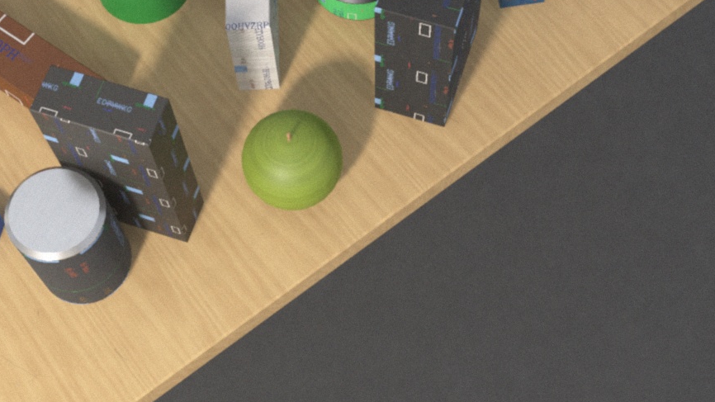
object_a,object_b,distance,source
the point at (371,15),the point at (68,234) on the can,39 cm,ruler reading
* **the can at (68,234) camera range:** 99.7 cm
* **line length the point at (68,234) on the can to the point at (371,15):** 39 cm
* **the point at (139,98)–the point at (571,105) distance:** 114.6 cm
